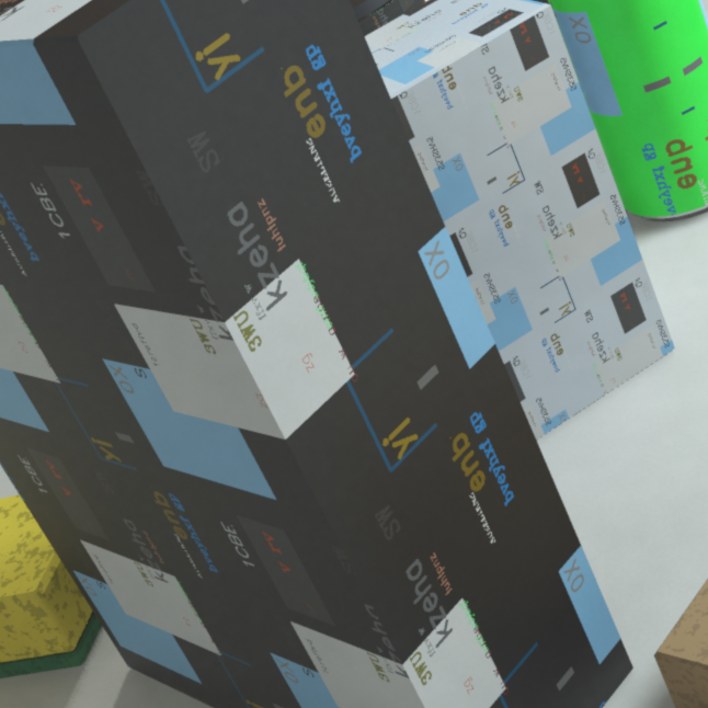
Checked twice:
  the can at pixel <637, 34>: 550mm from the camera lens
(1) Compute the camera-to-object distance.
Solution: 550mm
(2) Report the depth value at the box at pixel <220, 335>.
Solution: 309mm
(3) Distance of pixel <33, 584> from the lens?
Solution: 497mm
